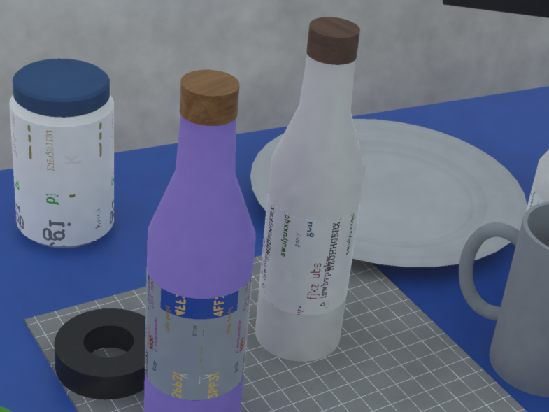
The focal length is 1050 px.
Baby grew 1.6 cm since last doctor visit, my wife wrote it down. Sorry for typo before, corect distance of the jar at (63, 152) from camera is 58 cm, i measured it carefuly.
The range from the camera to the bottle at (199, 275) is 43.7 cm.
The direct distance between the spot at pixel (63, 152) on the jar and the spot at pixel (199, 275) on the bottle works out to 17.6 cm.
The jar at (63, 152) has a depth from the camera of 58 cm.
